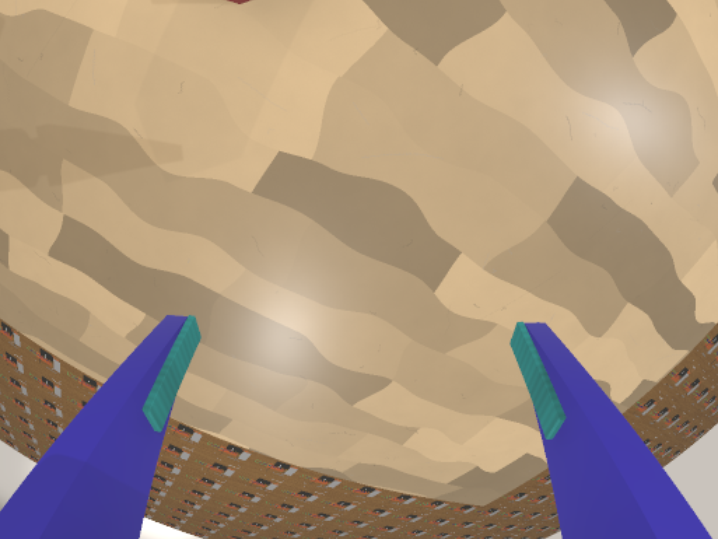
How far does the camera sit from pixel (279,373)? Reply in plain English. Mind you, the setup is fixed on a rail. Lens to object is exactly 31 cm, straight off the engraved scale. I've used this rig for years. The camera is separated from pixel (279,373) by 31 cm.
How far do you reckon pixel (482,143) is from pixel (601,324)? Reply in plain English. The straight-line distance between pixel (482,143) and pixel (601,324) is 20.1 cm.
